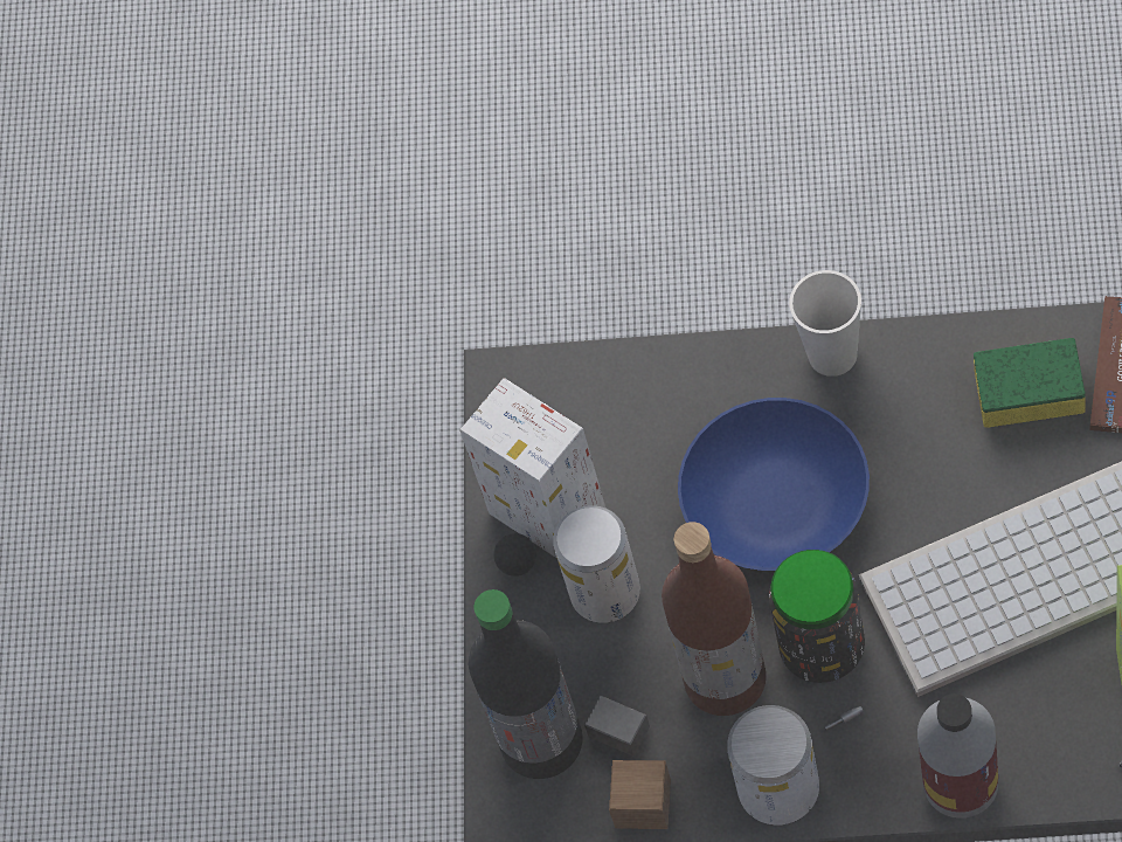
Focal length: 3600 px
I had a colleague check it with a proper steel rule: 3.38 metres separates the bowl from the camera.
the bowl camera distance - 3.38 metres
